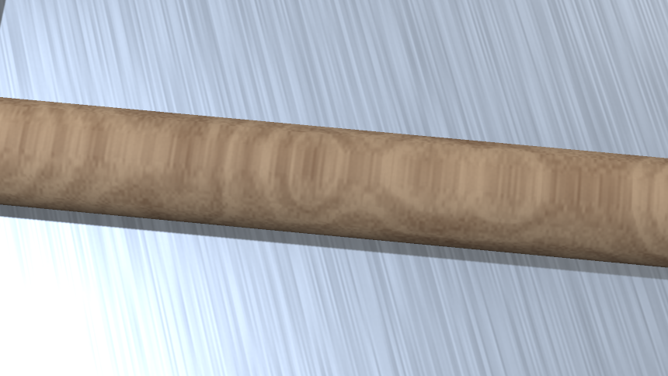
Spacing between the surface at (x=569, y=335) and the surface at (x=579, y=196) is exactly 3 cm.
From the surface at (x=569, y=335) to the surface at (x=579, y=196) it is 3 cm.
